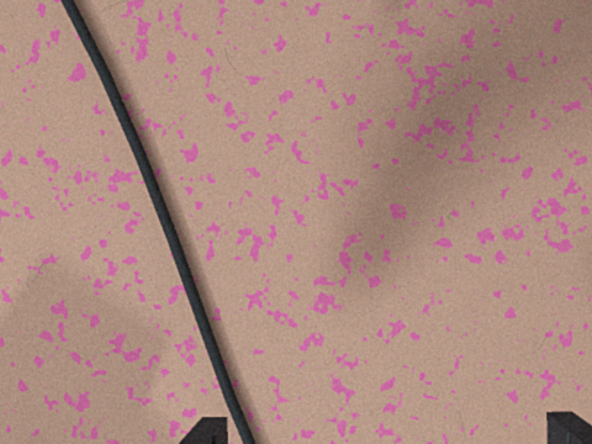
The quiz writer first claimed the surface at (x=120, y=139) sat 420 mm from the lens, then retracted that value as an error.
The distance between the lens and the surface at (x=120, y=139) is 232 mm.
